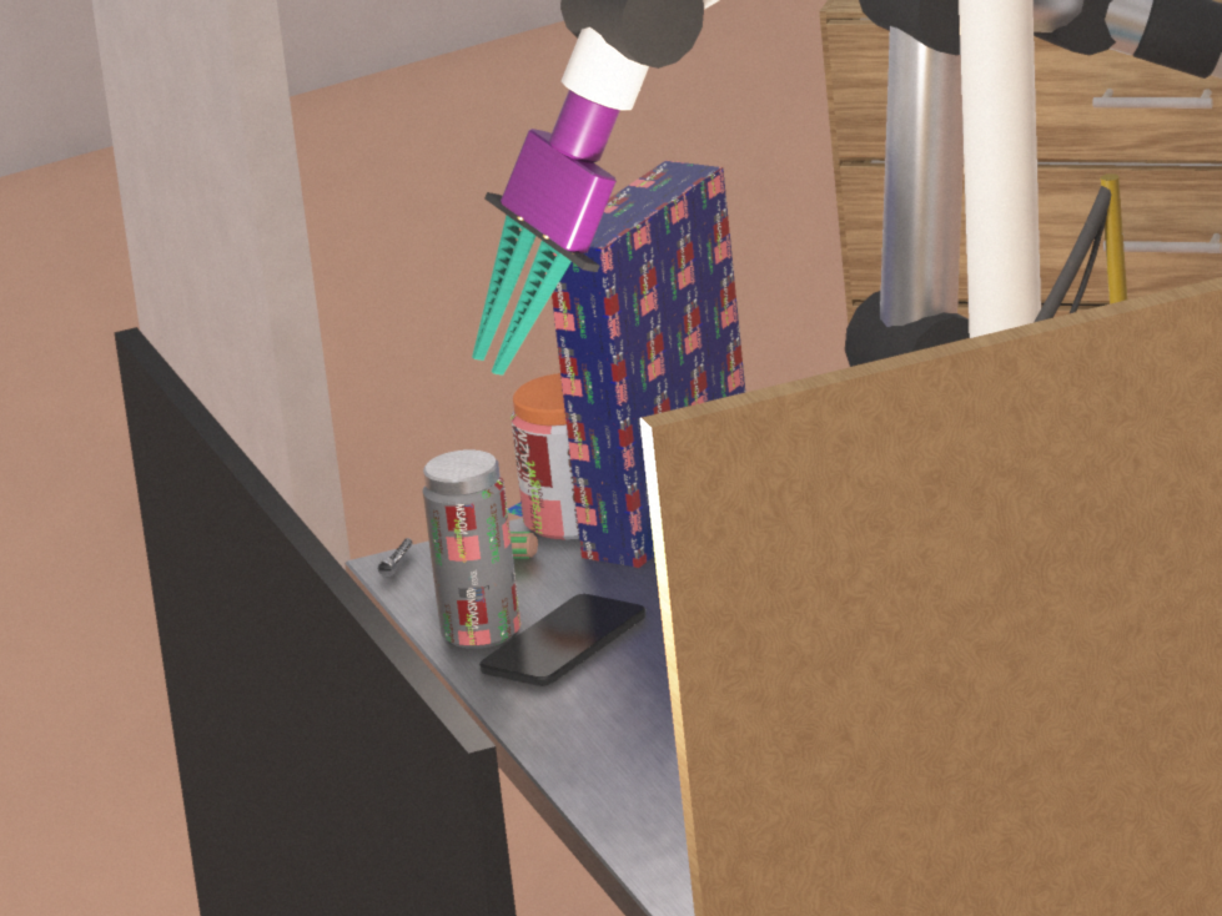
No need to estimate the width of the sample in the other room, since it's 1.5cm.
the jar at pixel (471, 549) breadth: 6cm
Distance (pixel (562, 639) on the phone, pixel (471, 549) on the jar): 11cm
